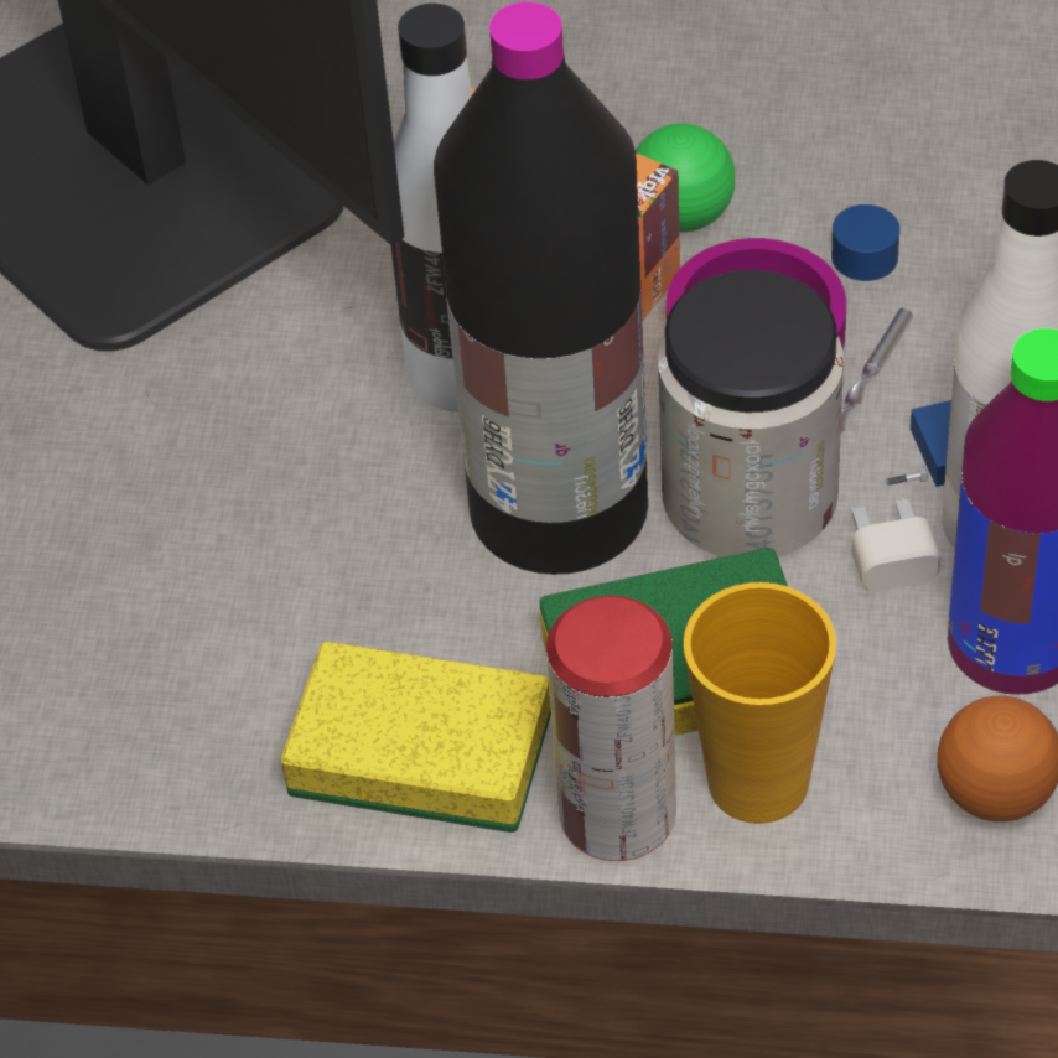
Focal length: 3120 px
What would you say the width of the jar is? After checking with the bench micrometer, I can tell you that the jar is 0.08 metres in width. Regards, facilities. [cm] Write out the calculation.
Real size ~ 8.0 cm, as given
So the width is 8.0 cm.
